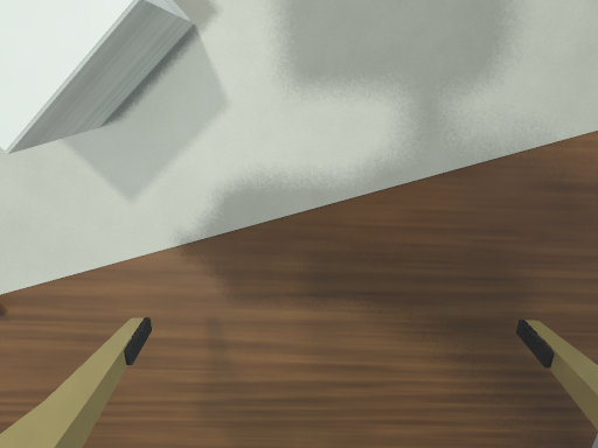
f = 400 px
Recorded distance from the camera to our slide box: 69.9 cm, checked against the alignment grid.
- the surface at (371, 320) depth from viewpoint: 17 cm
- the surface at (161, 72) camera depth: 13.2 cm
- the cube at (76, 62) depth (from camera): 8.6 cm
